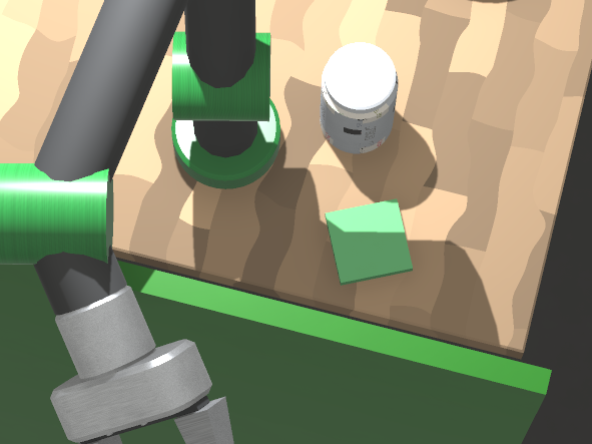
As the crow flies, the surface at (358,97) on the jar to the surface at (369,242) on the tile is 0.16 meters.
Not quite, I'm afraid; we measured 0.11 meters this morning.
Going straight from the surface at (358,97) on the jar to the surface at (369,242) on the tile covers 0.11 meters.
